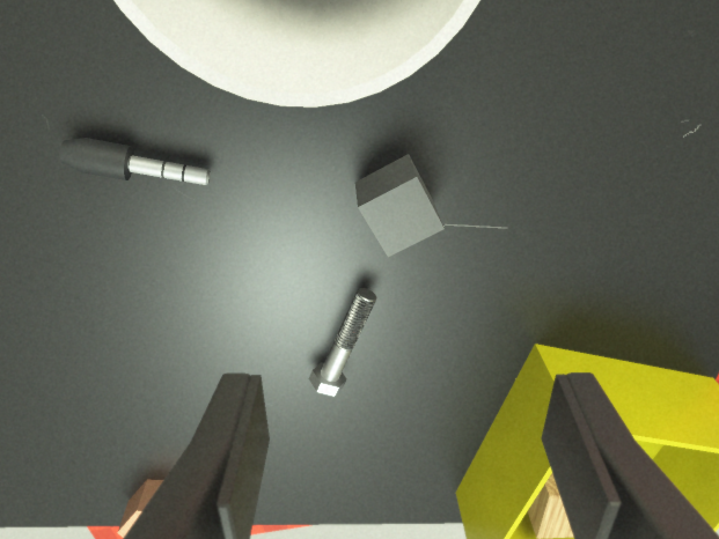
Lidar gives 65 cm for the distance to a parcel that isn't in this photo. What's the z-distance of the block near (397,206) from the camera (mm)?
Relative to the camera, the block near (397,206) sits at a depth of 214 mm.
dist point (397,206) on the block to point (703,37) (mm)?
Measured point to point, point (397,206) on the block and point (703,37) are 133 mm apart.
